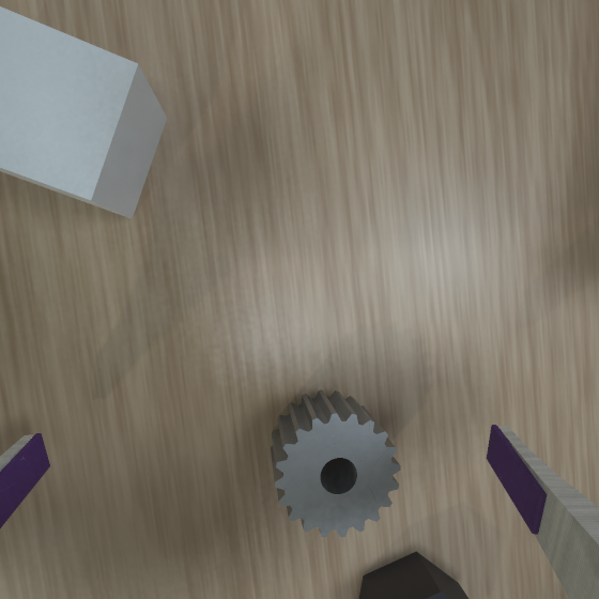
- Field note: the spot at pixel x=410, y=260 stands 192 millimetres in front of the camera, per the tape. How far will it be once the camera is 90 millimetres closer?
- 102 millimetres
